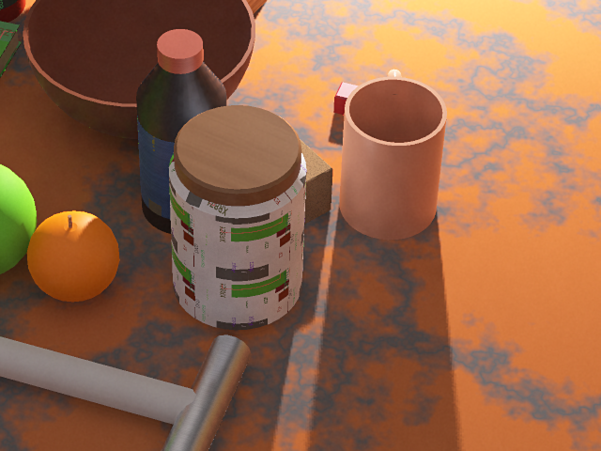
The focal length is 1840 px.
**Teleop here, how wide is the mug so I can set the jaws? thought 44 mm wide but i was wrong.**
~68 mm

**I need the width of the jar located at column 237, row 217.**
~85 mm

